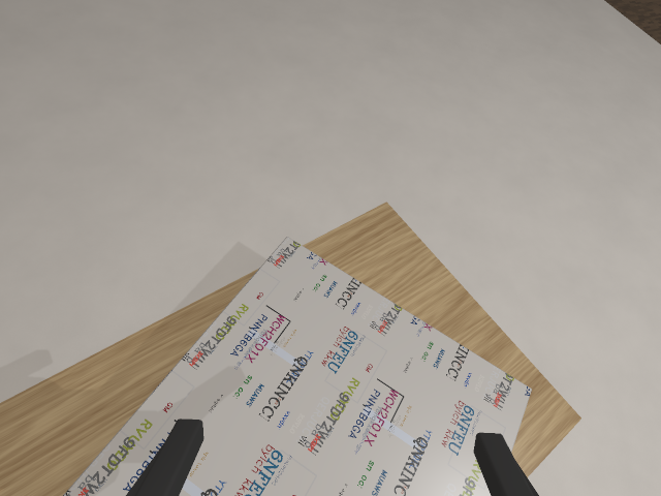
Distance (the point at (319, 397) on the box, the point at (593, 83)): 629 millimetres.
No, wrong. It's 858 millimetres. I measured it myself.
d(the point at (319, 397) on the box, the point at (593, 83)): 858 millimetres.
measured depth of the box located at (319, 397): 364 millimetres.
